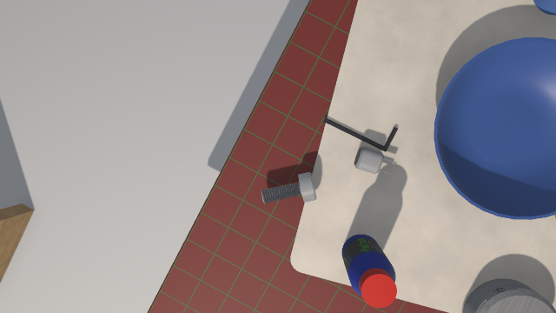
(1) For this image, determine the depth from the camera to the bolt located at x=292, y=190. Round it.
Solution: 38cm.
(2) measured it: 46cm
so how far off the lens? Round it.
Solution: 46cm.
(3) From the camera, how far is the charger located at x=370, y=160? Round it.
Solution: 44cm.
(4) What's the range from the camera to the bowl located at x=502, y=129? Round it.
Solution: 46cm.
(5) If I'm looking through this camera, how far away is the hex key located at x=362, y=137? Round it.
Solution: 47cm.
